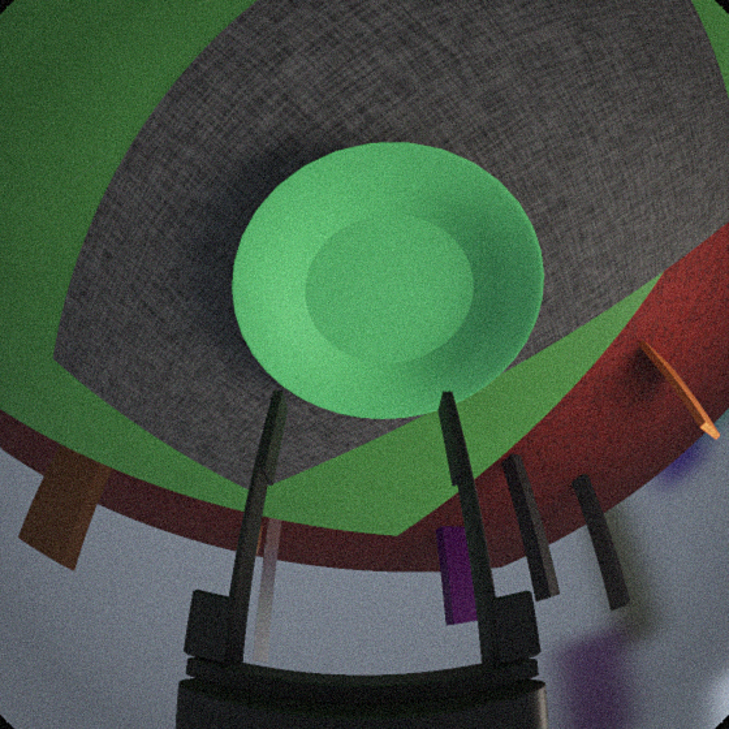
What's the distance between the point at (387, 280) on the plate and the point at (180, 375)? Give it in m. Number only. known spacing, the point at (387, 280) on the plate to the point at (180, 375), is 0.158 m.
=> 0.158
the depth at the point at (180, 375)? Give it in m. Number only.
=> 0.198
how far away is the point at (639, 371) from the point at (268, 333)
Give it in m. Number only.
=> 1.704
